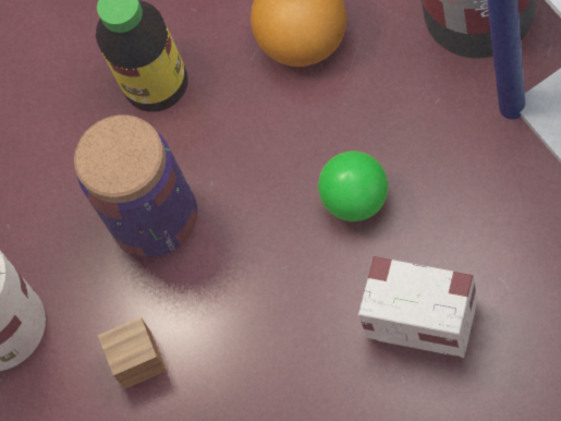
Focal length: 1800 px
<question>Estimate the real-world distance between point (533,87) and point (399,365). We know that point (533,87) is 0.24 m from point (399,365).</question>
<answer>0.24 m.</answer>
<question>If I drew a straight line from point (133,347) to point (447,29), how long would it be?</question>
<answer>Around 0.33 m.</answer>
